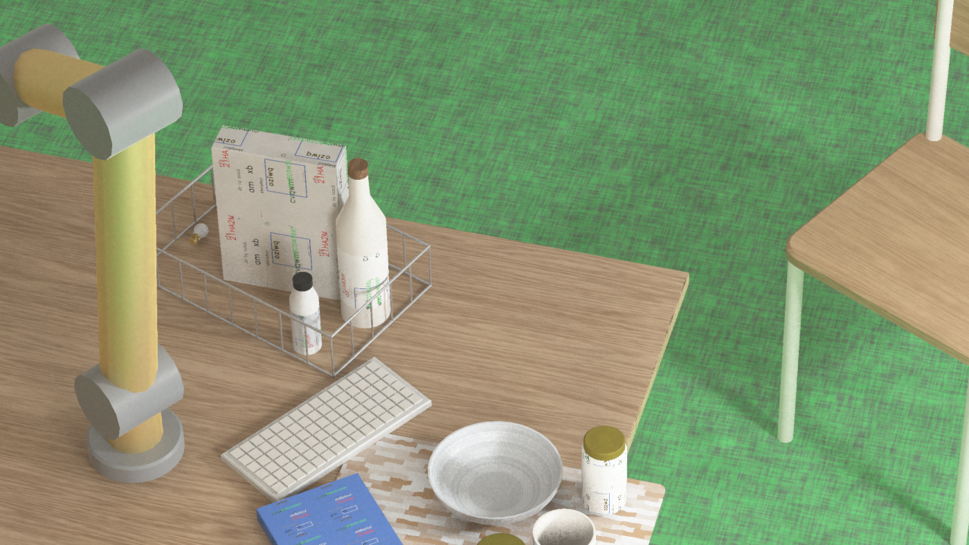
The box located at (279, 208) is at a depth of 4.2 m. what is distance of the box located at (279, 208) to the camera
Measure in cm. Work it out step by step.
Distance = 420.0 cm (given)
No estimate is needed, so the answer is 420.0 cm.
